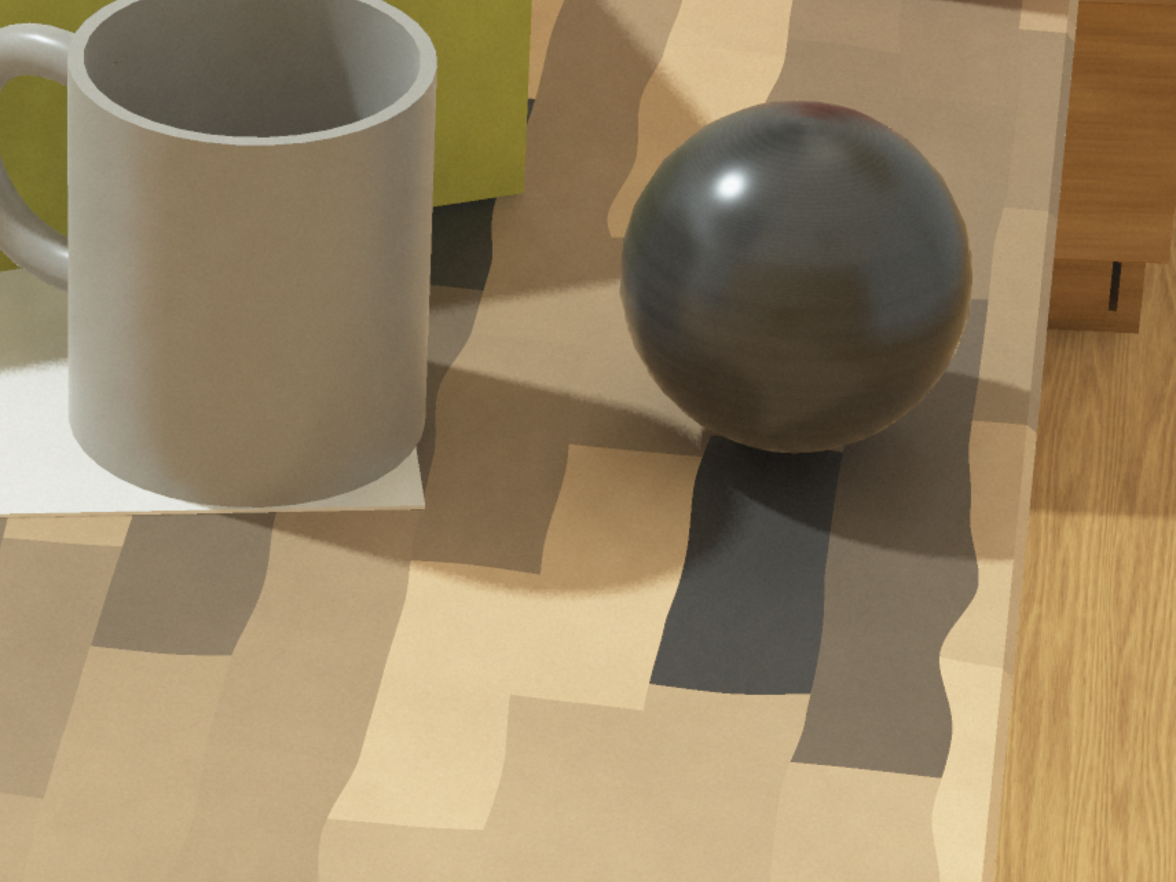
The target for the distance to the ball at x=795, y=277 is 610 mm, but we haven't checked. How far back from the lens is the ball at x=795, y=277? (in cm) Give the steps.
Physical size ~ 6.5 cm
Endpoints: (621, 276), (971, 276)
Apparent size = 971 - 621 = 350 px
Focal length ~ 5830 px
Depth = focal length * physical size / apparent size = 5830 * 6.5 / 350 = 108.3 cm
